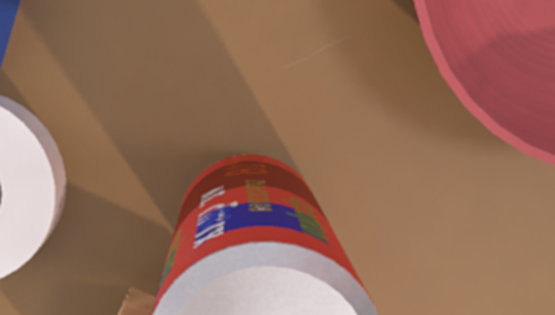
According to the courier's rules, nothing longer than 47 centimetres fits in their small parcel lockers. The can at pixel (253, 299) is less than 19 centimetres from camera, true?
Yes.
